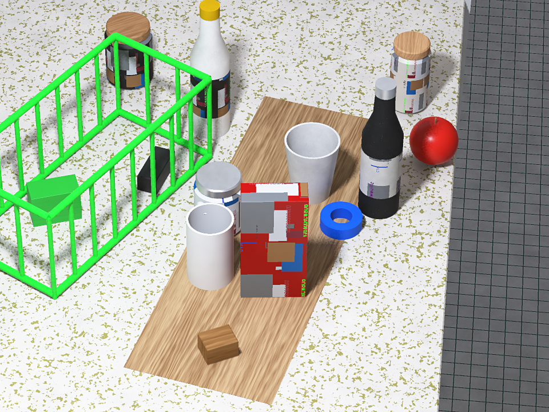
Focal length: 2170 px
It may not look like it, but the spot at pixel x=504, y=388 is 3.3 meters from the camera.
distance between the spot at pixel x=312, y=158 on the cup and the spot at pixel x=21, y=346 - 0.4 meters
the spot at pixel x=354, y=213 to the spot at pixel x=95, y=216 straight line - 0.3 meters
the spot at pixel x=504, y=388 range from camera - 3.3 meters
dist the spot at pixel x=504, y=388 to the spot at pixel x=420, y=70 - 0.8 meters
